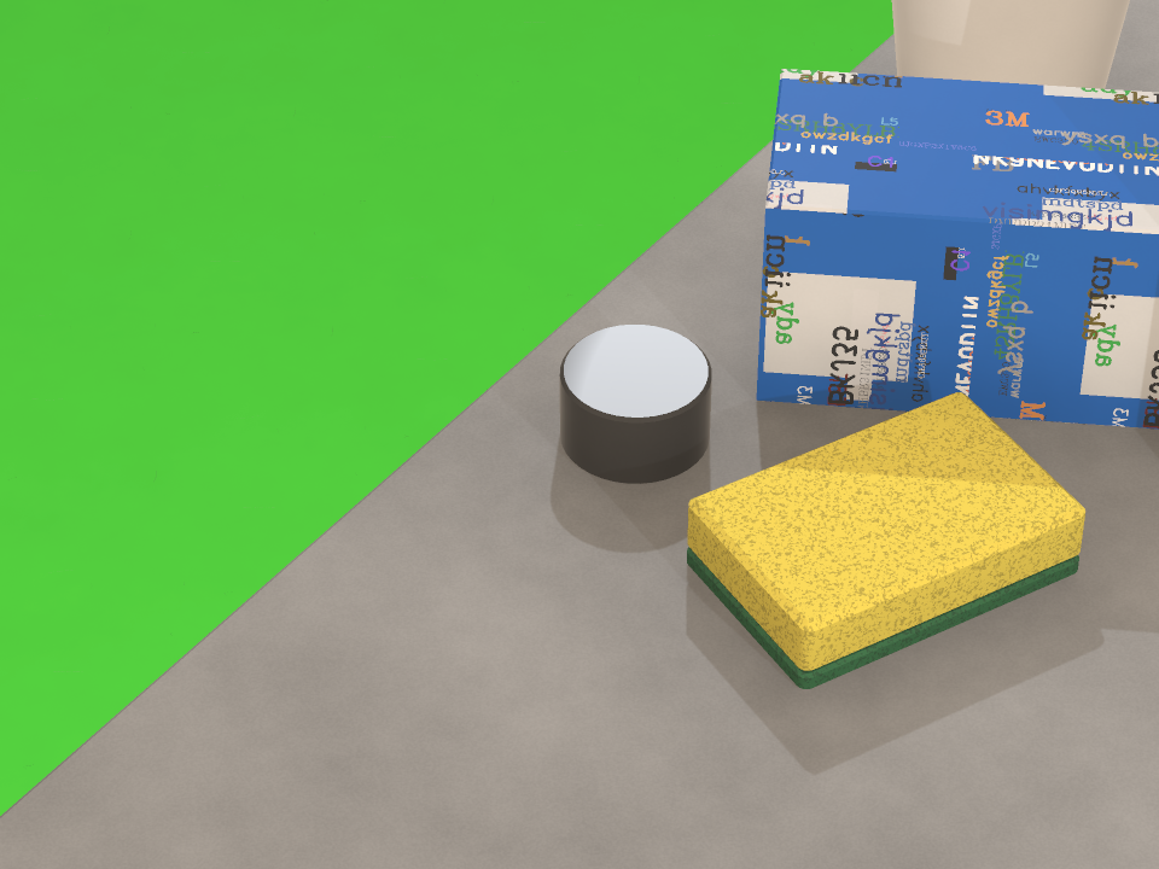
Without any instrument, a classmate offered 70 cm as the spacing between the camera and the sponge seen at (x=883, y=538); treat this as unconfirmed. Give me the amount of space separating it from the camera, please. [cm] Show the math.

Actual size ≈ 9.5 cm
Opposite edges: (724, 605), (1041, 467)
Apparent size = √((1041 − 724)² + (605 − 467)²) = 346 px
Focal length ≈ 3380 px
Depth = focal length × actual size ÷ apparent size = 3380 × 9.5 ÷ 346 = 92.8 cm
